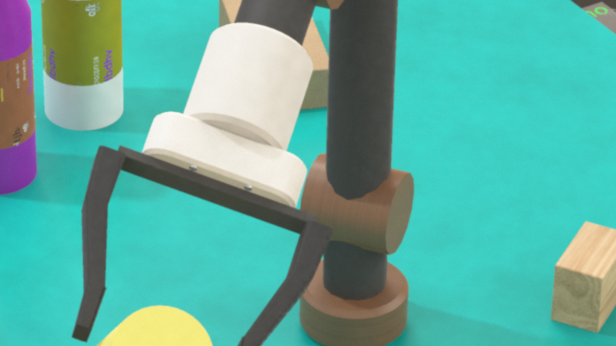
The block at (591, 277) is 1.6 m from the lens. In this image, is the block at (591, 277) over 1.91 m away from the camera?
Nope.
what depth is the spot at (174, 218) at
1.7 m.
